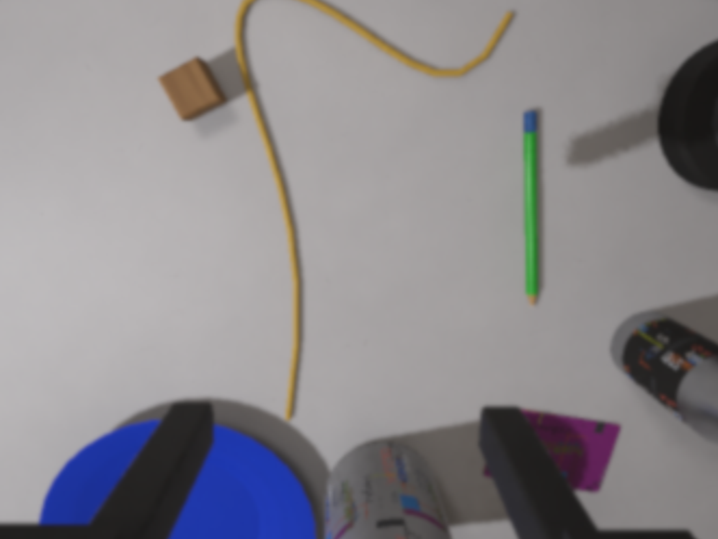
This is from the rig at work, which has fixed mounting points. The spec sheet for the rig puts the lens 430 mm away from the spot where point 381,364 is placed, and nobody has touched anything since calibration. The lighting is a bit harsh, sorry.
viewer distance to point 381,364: 430 mm
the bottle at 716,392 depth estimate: 328 mm
